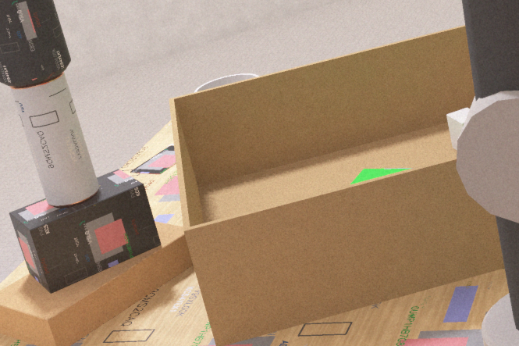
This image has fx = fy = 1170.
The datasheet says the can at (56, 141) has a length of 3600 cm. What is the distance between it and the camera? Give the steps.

3600 cm can't be right, so I'll go by the picture.
Physical span ≈ 12.8 cm
Opposite edges: (38, 83), (75, 204)
Apparent span = √((75 − 38)² + (204 − 83)²) = 127 px
Depth = focal length × physical span / apparent span = 1170 × 12.8 / 127 = 117.9 cm
